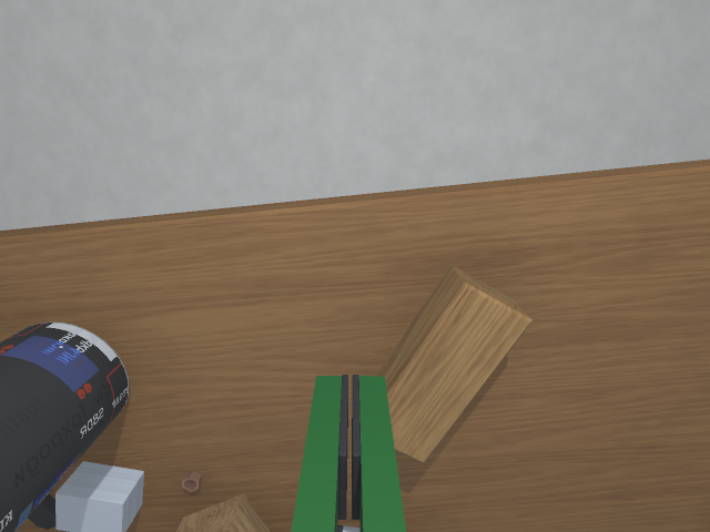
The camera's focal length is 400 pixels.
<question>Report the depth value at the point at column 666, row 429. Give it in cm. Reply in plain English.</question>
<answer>About 22.7 cm from the camera.</answer>
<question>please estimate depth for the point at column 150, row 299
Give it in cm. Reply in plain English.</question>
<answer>Roughly 20.5 cm.</answer>
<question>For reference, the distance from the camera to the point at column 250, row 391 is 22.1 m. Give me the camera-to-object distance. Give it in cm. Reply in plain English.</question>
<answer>Roughly 22.1 cm. The 22.1 m figure must have the wrong number or unit.</answer>
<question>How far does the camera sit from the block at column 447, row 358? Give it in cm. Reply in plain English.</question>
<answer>Looks like 18.1 cm.</answer>
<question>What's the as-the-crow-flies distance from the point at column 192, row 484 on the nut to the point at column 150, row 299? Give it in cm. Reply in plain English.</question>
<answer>Somewhere around 11.9 cm.</answer>
